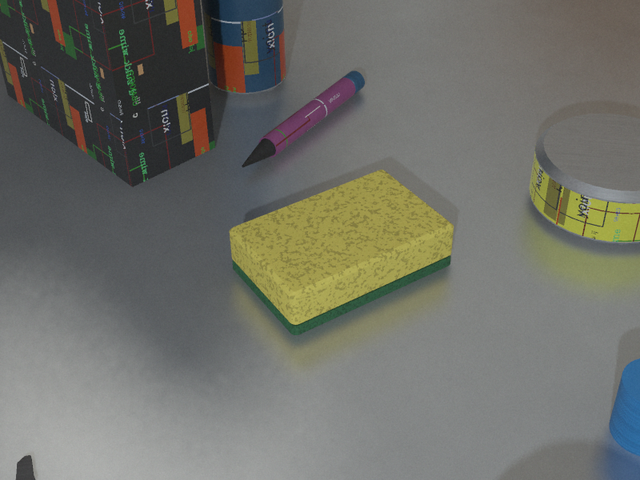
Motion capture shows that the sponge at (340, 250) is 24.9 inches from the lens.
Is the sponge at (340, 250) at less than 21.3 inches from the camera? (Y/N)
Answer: N.
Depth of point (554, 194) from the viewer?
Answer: 27.2 inches.
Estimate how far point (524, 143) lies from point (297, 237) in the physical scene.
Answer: 10.3 inches.
